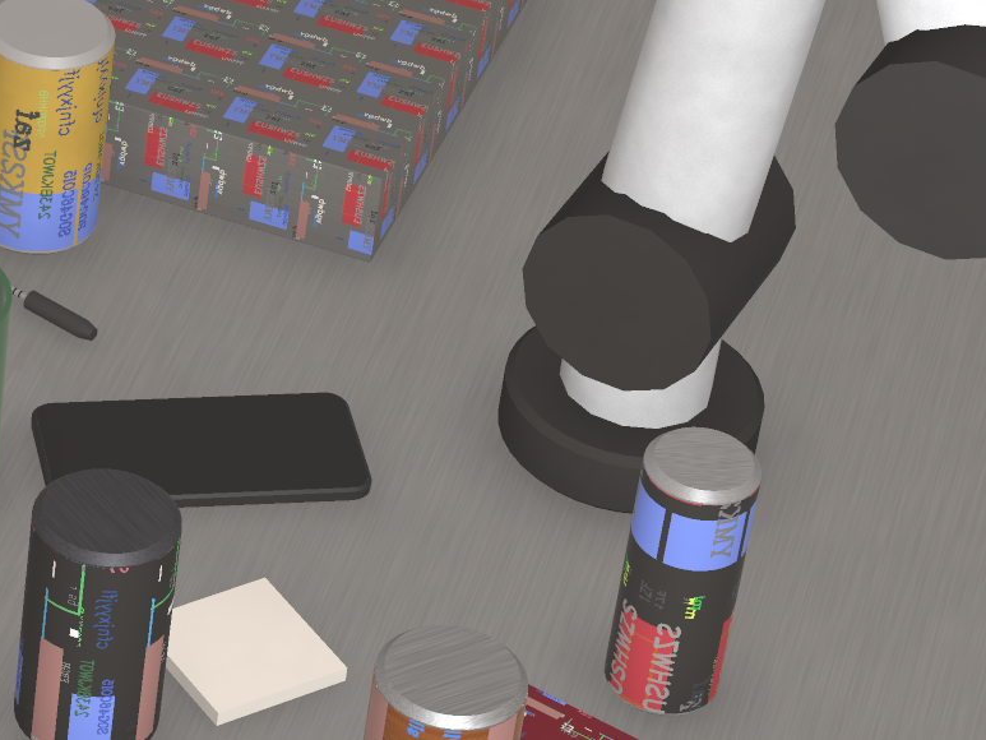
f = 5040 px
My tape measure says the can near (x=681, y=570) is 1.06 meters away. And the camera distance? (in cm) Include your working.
Depth ≈ 106.0 cm (given)
Answer: 106.0 cm
